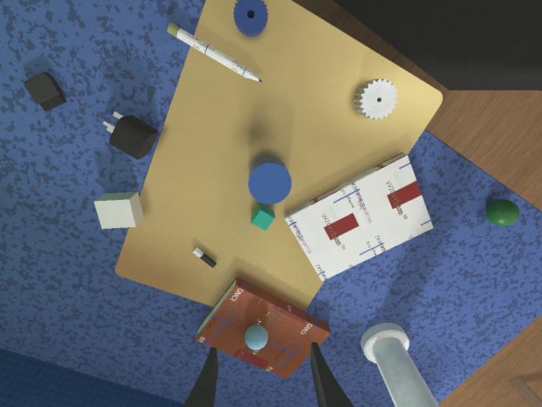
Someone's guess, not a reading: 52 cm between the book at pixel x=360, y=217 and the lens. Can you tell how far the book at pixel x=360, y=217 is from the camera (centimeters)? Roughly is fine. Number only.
44
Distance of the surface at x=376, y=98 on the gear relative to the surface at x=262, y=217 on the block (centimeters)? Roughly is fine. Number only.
22
